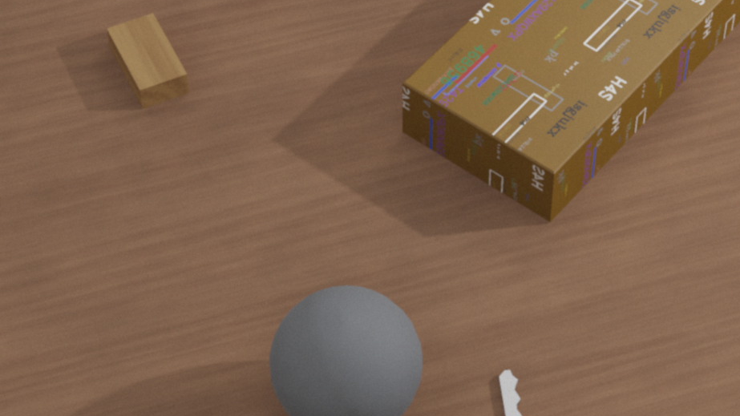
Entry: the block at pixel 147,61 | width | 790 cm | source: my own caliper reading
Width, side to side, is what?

Roughly 2.7 cm. The 790 cm figure must have the wrong number or unit.

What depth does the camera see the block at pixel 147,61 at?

110.4 cm

